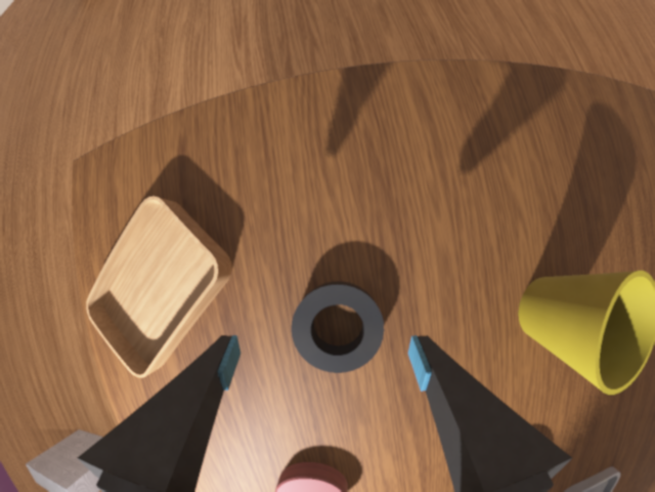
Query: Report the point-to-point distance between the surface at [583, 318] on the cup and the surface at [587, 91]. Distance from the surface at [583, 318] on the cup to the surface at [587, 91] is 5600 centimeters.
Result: Roughly 23.7 centimeters. The 5600 centimeters figure must have the wrong number or unit.
